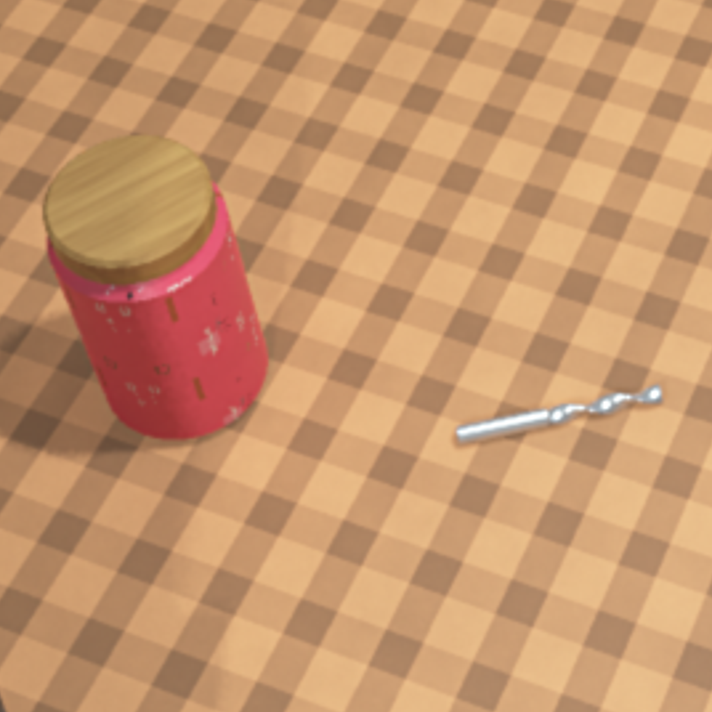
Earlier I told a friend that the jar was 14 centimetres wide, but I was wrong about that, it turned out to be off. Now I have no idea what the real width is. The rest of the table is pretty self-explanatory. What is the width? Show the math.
Distance ≈ 77.5 cm
Edges: (74, 314), (240, 259)
Size in the image = sqrt((240 - 74)^2 + (314 - 259)^2) = 175 px
Focal length ≈ 2020 px
Real size = distance * size in the image / focal length = 77.5 * 175 / 2020 = 6.7 cm
